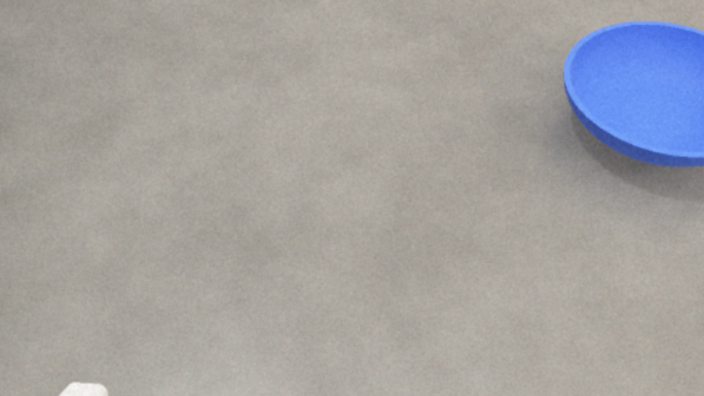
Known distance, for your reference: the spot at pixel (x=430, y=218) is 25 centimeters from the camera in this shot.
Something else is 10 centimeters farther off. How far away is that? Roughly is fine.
That comes to 35 centimeters.

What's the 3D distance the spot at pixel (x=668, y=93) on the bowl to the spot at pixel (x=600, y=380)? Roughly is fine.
It comes to 14 centimeters.

